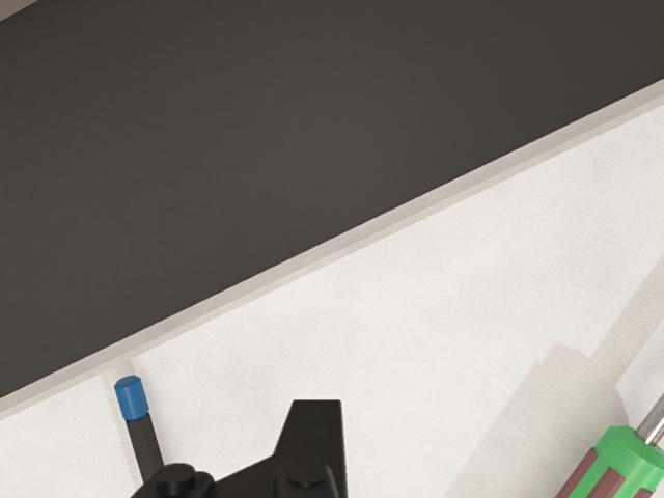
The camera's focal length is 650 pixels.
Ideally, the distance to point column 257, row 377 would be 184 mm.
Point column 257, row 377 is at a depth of 189 mm.
